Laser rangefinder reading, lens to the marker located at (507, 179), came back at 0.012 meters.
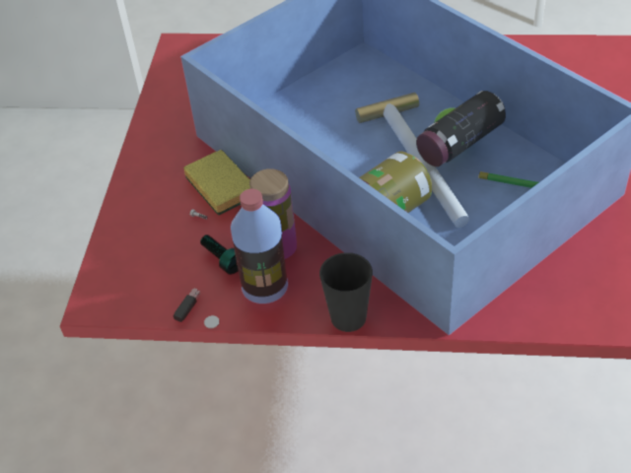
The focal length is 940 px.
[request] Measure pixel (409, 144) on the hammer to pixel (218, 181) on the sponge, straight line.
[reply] ~0.32 meters
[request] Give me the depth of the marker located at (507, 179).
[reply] 0.012 meters can't be right. It looks like about 1.51 meters.
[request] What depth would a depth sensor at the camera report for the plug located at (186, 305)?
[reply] Somewhere near 1.37 meters.
